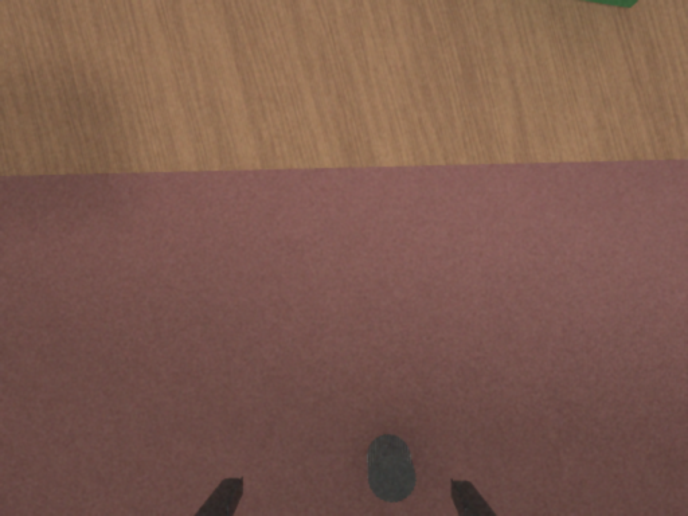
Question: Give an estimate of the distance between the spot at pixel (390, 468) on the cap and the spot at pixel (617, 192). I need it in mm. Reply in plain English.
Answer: They're about 133 mm apart.

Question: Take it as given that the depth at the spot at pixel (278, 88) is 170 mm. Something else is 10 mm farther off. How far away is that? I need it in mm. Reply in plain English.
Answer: That would be 180 mm.

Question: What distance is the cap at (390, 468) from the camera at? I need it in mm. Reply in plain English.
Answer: 150 mm.

